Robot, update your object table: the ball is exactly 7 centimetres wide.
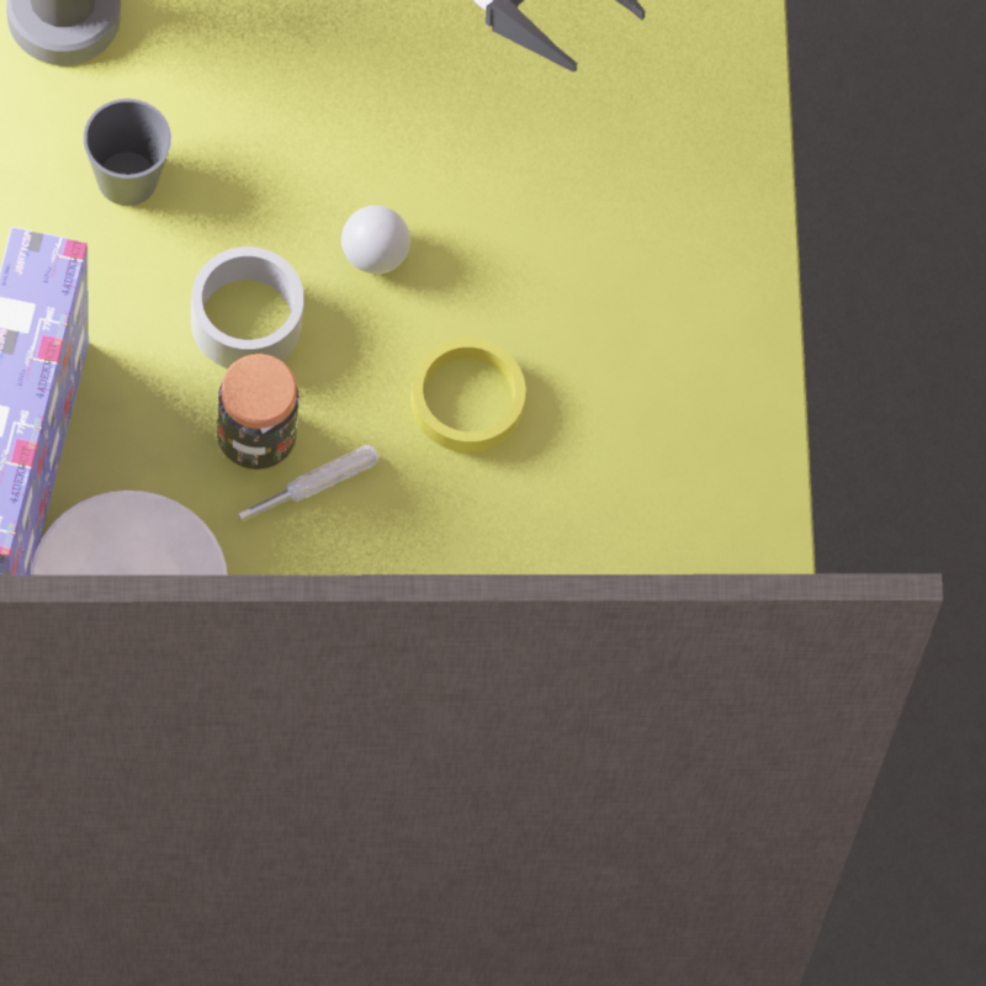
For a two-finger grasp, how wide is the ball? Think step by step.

Real size = 7.0 cm (your figure)
Answer: 7.0 cm
